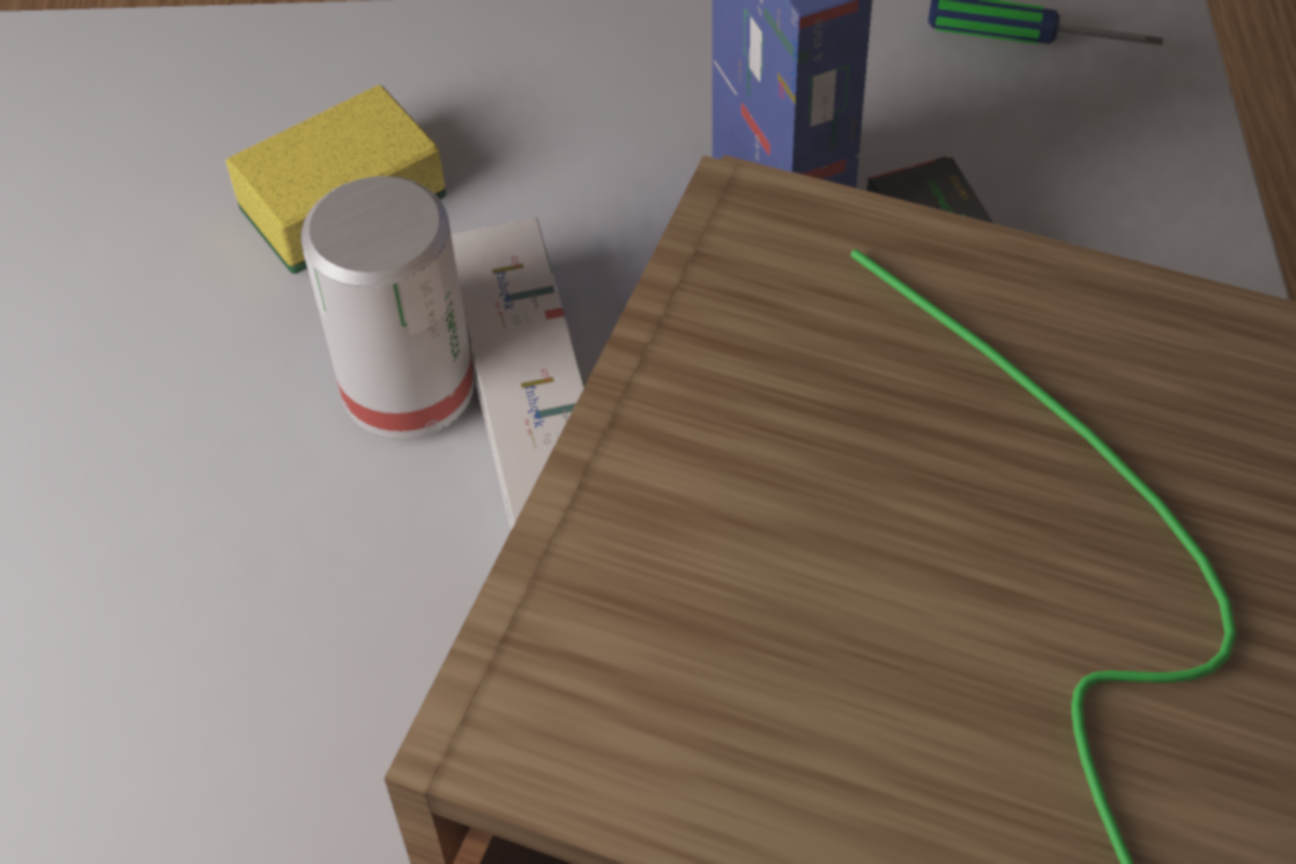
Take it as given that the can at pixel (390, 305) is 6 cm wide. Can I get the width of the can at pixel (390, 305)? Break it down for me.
Actual size = 6.0 cm, as given
There's nothing to calculate: the width is 6.0 cm.
